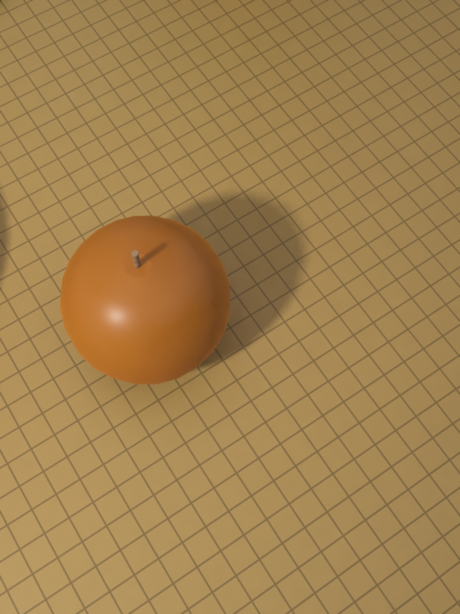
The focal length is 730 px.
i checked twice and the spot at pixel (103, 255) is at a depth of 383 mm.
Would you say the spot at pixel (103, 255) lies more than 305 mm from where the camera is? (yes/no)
Yes.
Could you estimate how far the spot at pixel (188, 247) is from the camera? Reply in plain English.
It's 391 mm away.
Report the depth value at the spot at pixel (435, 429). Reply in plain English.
436 mm.
